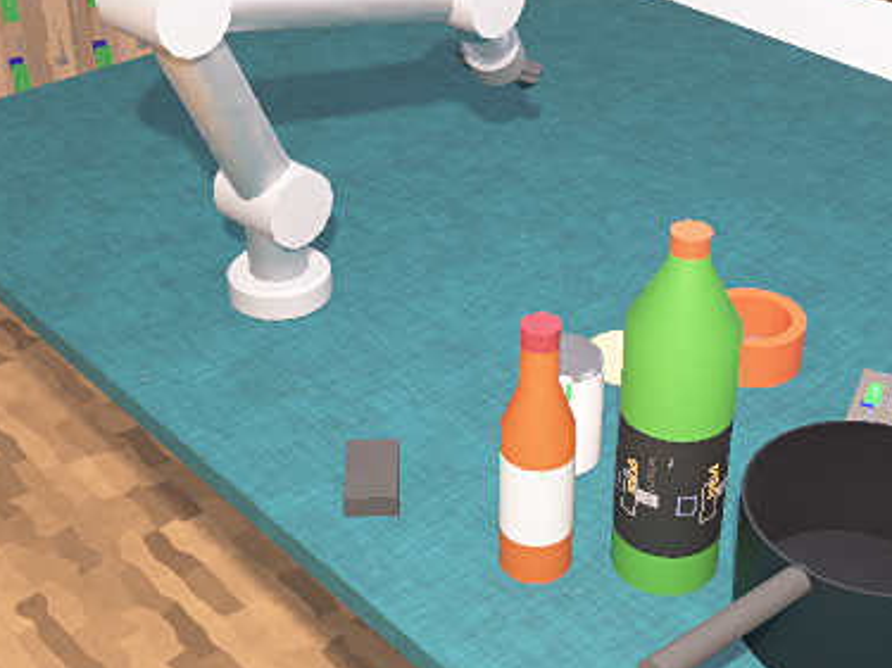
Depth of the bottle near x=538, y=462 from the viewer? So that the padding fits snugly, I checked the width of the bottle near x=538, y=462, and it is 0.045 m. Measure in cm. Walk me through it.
Physical size = 4.5 cm (given)
Opposite edges: (500, 449), (574, 449)
Apparent size = 574 - 500 = 74 px
Focal length ≈ 1450 px
Depth = focal length * physical size / apparent size = 1450 * 4.5 / 74 = 88.2 cm
